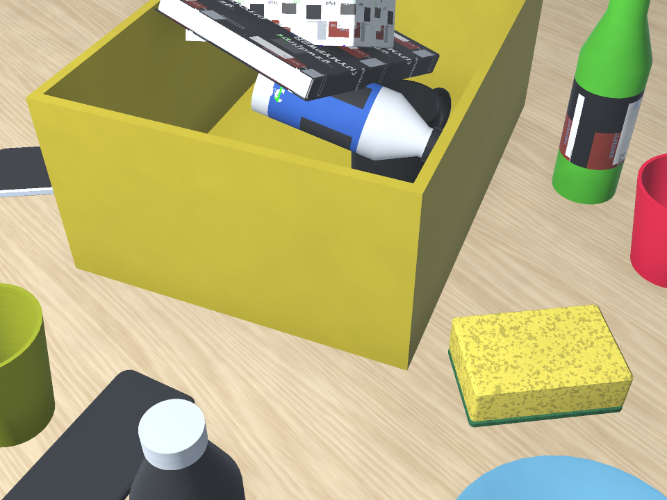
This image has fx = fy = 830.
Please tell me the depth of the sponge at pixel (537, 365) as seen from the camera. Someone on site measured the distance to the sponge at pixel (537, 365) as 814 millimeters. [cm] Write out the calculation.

Depth ≈ 81.4 cm (from the question)
No estimate is needed, so the answer is 81.4 cm.
